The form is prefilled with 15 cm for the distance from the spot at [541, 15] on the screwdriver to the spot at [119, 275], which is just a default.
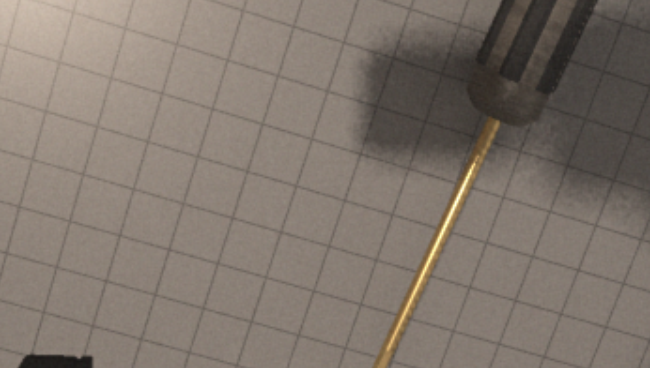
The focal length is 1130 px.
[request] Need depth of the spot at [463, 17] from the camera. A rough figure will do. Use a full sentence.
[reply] Relative to the camera, the spot at [463, 17] sits at a depth of 26 cm.
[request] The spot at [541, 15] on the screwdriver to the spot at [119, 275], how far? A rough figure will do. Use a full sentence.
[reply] The straight-line distance between the spot at [541, 15] on the screwdriver and the spot at [119, 275] is 12 cm.
